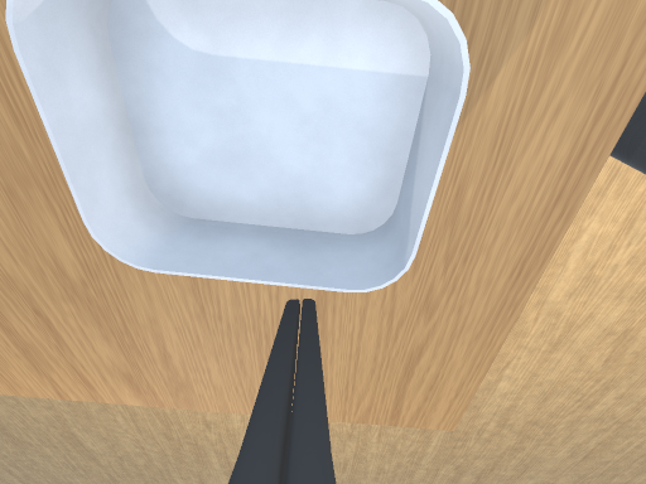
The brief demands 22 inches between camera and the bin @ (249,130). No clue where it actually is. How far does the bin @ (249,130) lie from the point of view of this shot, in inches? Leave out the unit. 9.4
